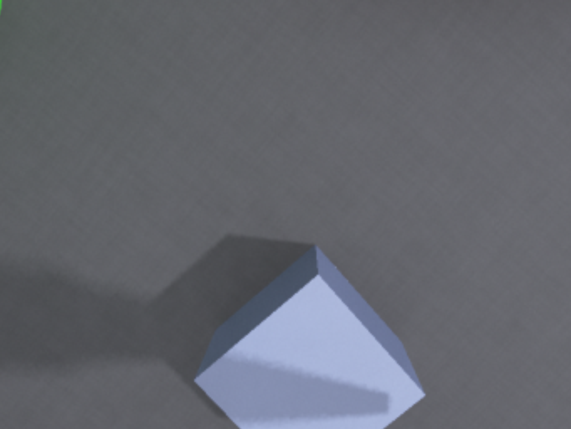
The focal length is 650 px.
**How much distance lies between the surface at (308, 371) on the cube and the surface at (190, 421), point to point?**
Somewhere around 6.7 centimetres.

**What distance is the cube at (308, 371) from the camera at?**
It's 16.4 centimetres away.

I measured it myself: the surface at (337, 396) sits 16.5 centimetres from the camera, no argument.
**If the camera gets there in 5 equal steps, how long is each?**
That comes to 3.3 centimetres.

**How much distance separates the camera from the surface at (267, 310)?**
Depth: 17.1 centimetres.

